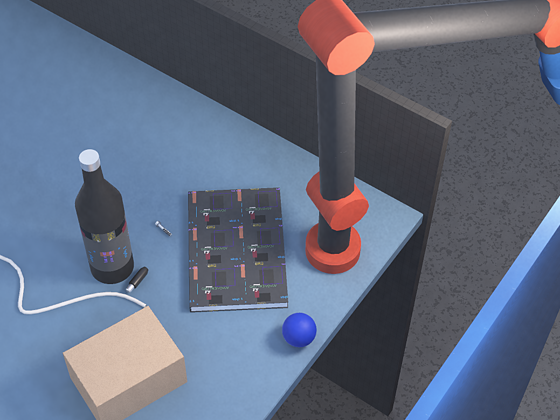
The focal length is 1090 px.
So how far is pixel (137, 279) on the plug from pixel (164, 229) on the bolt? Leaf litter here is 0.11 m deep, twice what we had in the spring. 0.12 m
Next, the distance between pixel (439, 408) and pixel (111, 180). 0.95 m
